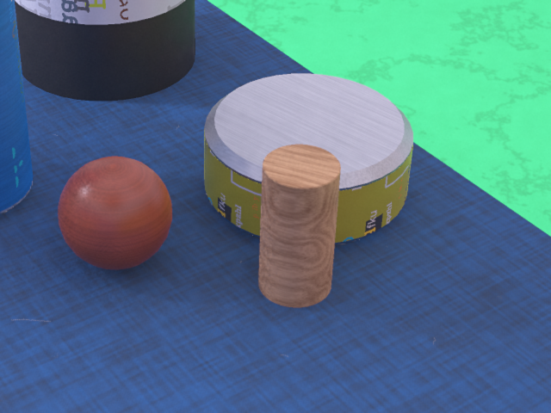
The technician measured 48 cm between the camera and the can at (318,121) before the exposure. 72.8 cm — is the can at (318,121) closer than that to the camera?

Yes.

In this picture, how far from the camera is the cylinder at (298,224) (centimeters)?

41.7

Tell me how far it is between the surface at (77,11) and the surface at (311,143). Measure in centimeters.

13.4

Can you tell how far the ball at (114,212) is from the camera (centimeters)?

42.7

